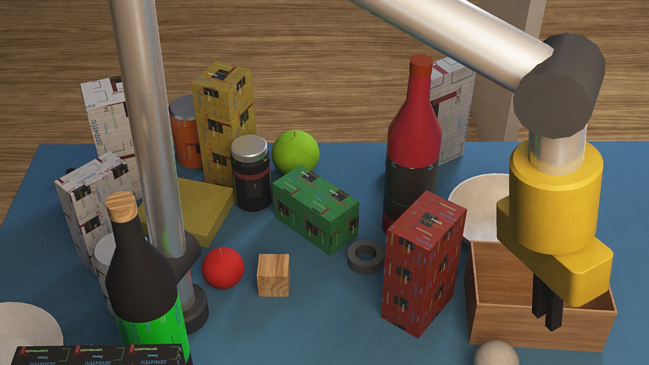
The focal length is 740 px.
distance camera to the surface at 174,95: 275.3 cm.
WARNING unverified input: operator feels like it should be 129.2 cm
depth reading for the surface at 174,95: 275.3 cm.
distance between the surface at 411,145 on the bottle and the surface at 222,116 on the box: 30.1 cm.
